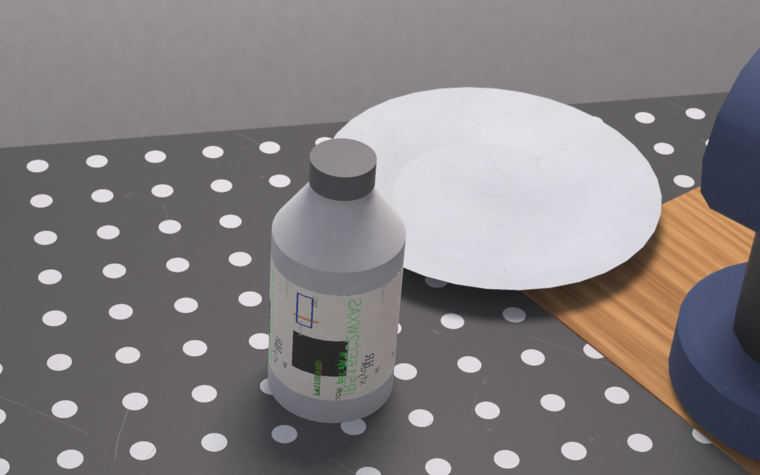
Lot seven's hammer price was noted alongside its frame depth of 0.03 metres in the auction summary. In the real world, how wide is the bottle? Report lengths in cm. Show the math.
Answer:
Distance: about 76.3 cm
Opposite edges: (270, 275), (401, 285)
Size in the image = sqrt((401 - 270)^2 + (285 - 275)^2) = 131 px
Focal length: about 1650 px
Real size = distance * size in the image / focal length = 76.3 * 131 / 1650 = 6.1 cm
